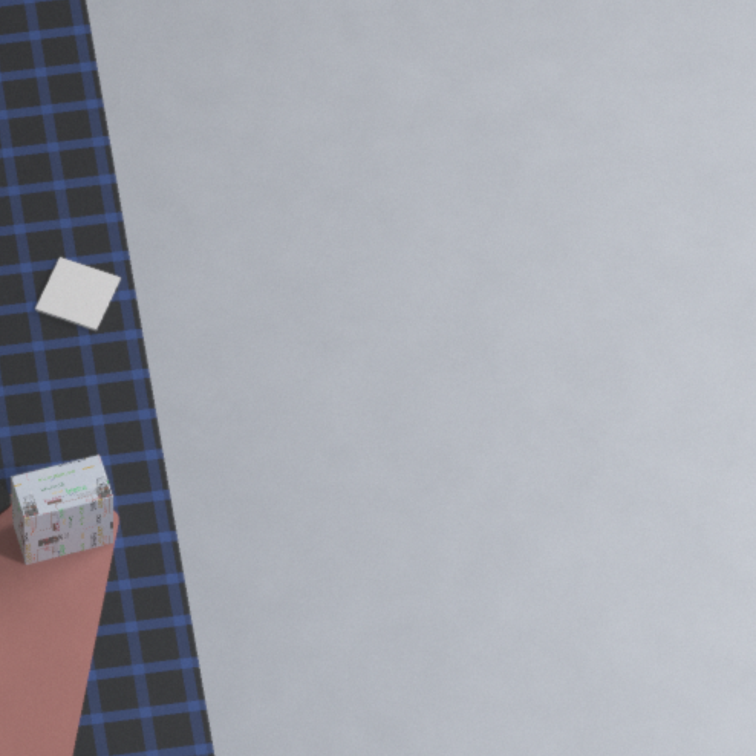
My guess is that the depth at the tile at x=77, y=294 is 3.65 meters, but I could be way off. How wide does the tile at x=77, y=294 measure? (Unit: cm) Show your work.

Distance from the camera: about 477.4 cm
Opposite edges: (47, 283), (108, 304)
Span in the image = sqrt((108 - 47)^2 + (304 - 283)^2) = 65 px
Focal length: about 5030 px
Actual span = distance from the camera * span in the image / focal length = 477.4 * 65 / 5030 = 6.2 cm
